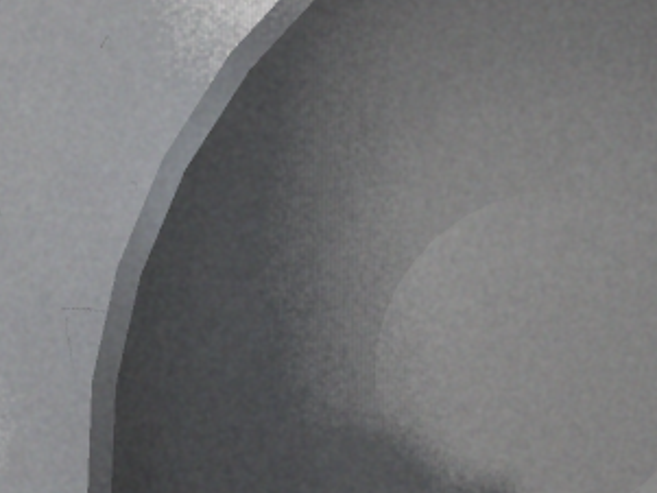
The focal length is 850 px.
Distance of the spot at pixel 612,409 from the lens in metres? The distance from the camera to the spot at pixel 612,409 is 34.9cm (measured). 0.349 m.
